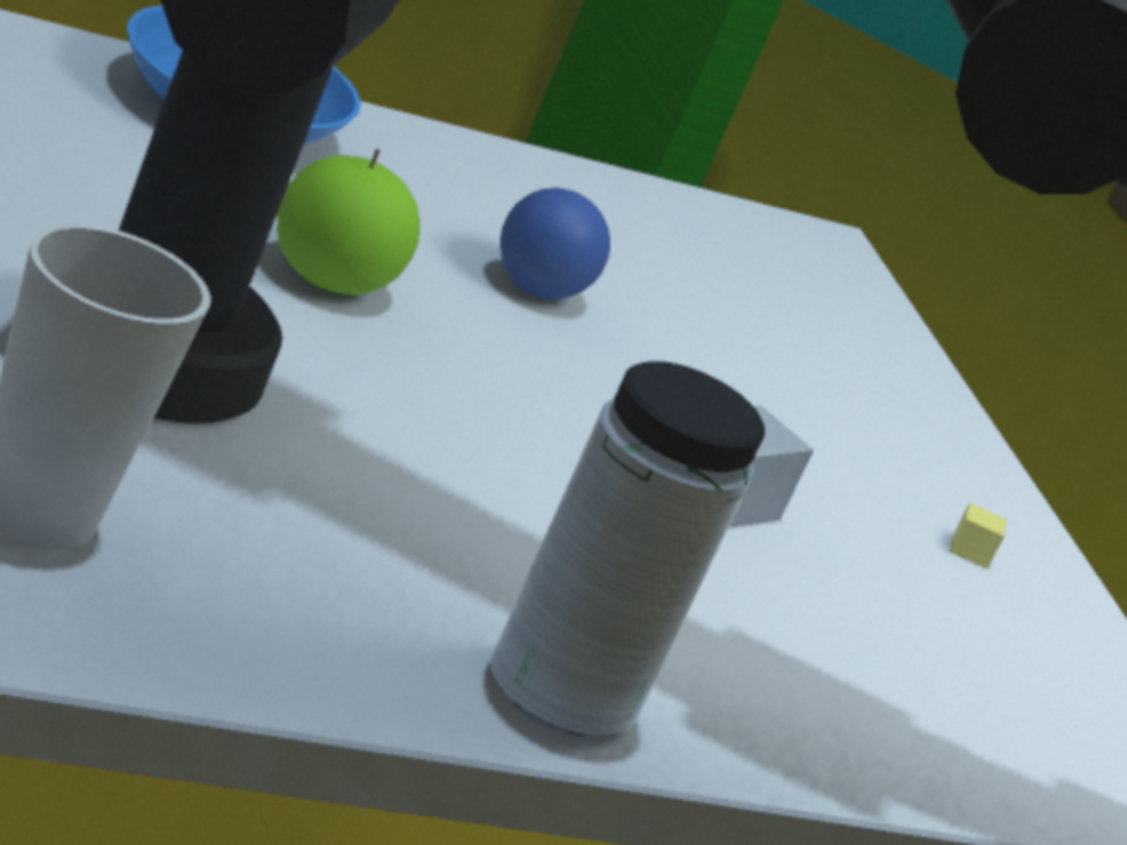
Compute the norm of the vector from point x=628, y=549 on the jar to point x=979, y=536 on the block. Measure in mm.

369 millimeters

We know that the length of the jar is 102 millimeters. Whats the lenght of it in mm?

102 millimeters

